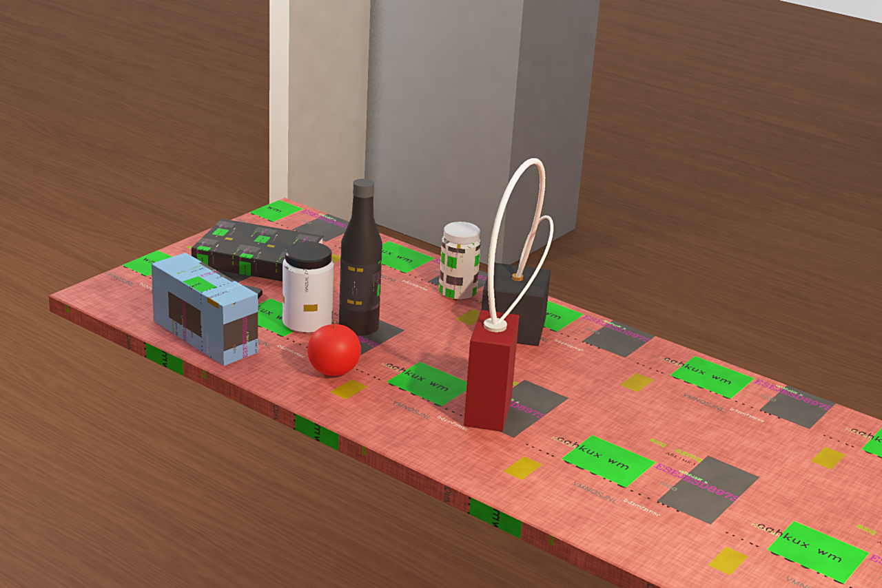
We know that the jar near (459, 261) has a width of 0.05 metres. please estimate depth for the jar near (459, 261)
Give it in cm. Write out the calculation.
Physical span: about 5.0 cm (as stated)
Edges: (440, 259), (479, 262)
Span in pixels = sqrt((479 - 440)^2 + (262 - 259)^2) = 39 px
Focal length: about 1430 px
Depth = focal length * physical span / span in pixels = 1430 * 5.0 / 39 = 183.3 cm
